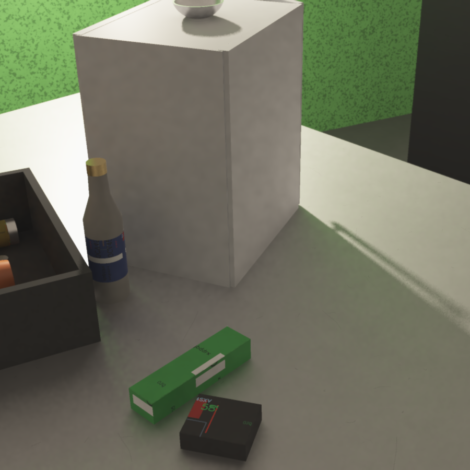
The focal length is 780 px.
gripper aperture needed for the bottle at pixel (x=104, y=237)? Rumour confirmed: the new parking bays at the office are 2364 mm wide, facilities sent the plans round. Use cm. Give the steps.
Distance ≈ 118.4 cm
Edge pixels: (84, 233), (122, 228)
Apparent size = sqrt((122 - 84)^2 + (233 - 228)^2) = 38 px
Real size = distance * apparent size / focal length = 118.4 * 38 / 780 = 5.8 cm
